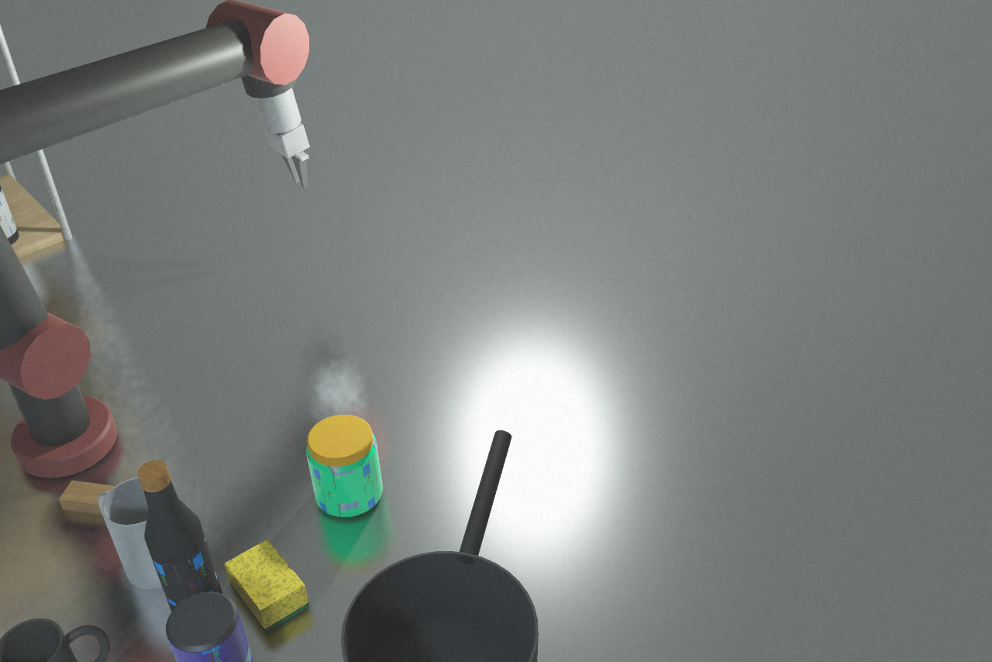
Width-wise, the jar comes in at 85 millimetres.
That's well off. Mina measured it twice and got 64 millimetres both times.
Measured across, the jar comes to 64 millimetres.
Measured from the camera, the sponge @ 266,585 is 884 millimetres away.
